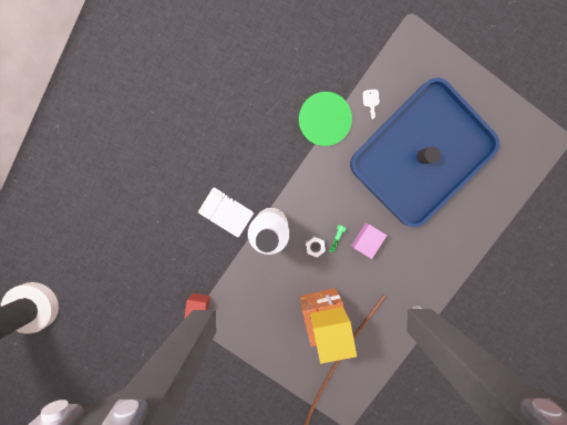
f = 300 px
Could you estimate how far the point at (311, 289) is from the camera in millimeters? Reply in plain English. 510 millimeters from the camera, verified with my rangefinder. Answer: It's 510 millimeters away.
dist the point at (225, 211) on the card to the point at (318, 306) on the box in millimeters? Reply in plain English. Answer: Straight line: 208 millimeters.
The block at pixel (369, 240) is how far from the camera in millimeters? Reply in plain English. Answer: 483 millimeters from the camera.
